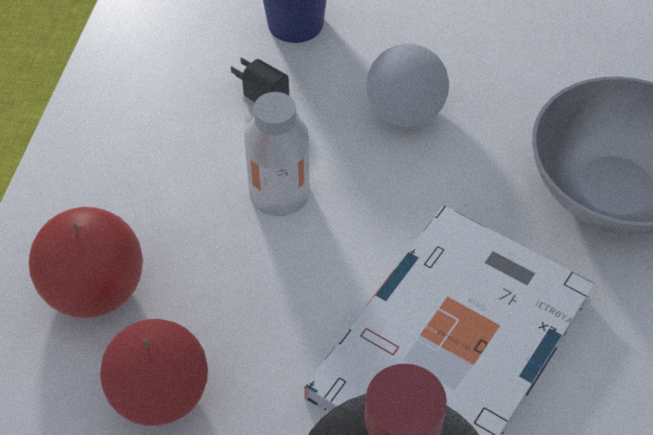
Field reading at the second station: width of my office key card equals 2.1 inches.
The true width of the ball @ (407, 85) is 2.6 inches.
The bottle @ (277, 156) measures 1.8 inches across.
